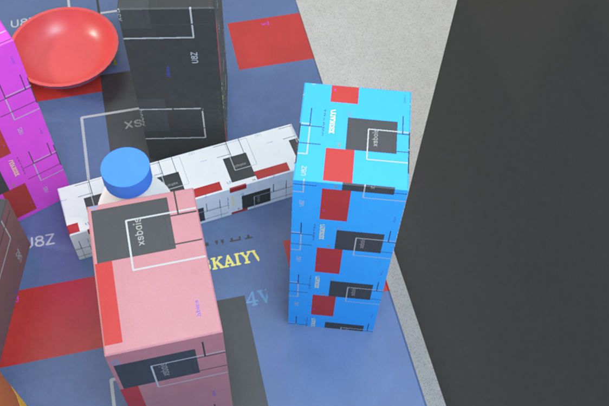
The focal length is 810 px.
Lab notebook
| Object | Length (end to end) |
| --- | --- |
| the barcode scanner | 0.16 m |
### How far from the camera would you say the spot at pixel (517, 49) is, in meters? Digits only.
0.824

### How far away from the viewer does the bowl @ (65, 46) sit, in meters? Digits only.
0.731

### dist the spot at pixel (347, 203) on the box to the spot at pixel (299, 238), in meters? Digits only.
0.05

